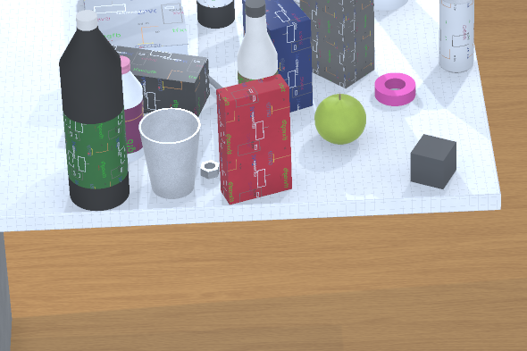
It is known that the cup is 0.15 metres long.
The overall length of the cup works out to 0.15 metres.
